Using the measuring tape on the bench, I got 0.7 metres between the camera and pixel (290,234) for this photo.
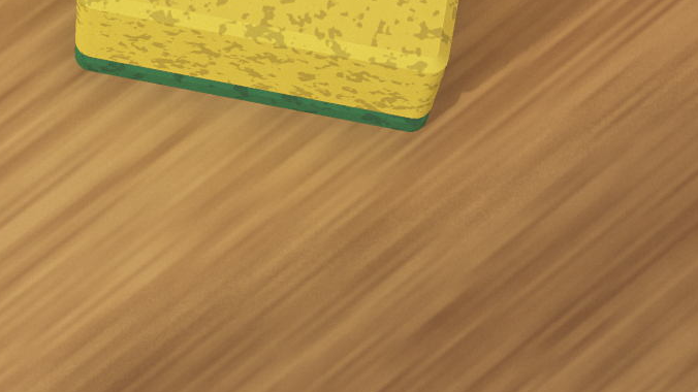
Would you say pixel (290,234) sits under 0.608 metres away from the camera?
no

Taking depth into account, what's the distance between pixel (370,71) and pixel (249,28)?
about 0.029 metres

